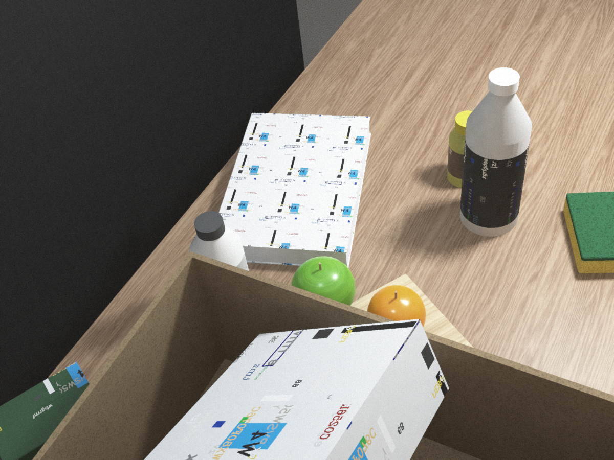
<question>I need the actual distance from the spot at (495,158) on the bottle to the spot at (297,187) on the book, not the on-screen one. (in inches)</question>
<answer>9.9</answer>
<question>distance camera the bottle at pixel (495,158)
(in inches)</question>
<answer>31.8</answer>
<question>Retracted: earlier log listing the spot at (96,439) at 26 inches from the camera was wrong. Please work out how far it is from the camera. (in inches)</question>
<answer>24.9</answer>
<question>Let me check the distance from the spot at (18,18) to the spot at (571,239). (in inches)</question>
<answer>28.6</answer>
